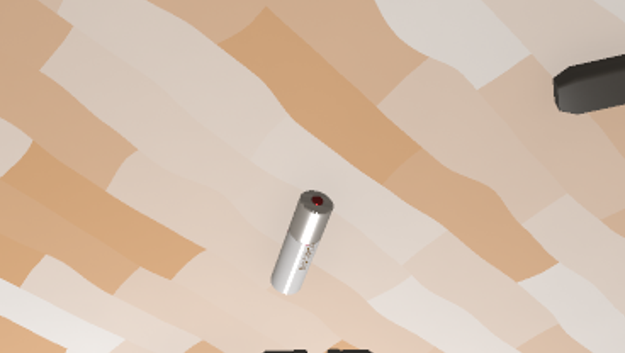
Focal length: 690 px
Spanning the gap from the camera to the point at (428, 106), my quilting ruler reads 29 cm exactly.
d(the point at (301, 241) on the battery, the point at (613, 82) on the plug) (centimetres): 15
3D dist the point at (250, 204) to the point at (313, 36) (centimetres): 9
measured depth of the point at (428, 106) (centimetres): 29
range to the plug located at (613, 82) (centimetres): 27
